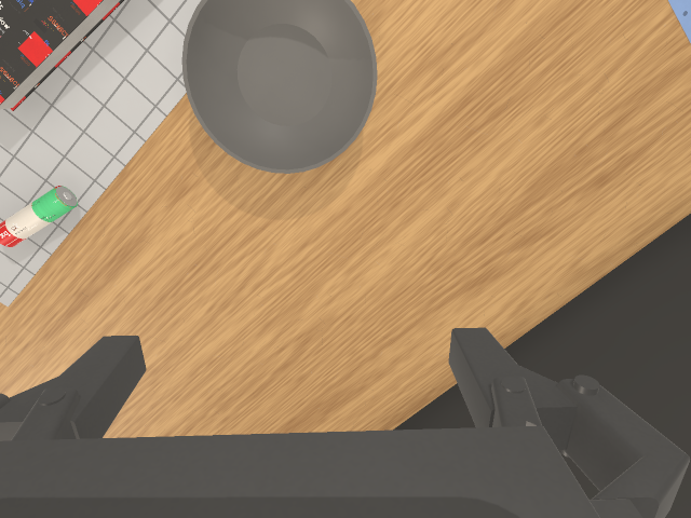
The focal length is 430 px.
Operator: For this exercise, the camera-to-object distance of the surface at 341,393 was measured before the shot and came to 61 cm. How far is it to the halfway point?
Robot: That comes to 30.5 cm.
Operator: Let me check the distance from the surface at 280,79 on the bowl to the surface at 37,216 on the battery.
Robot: The straight-line distance between the surface at 280,79 on the bowl and the surface at 37,216 on the battery is 29.9 cm.
